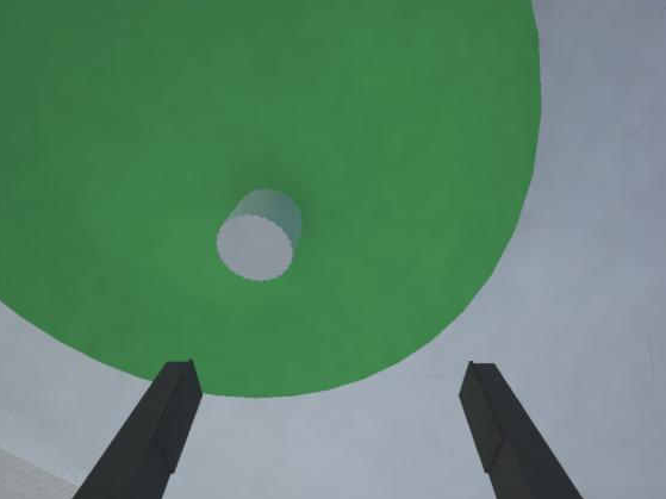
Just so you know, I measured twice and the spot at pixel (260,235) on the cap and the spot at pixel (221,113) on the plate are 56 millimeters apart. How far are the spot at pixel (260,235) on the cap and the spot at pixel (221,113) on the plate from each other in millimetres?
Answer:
56 millimeters.
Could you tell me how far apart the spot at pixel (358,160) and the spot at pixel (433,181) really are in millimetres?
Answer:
35 millimeters.
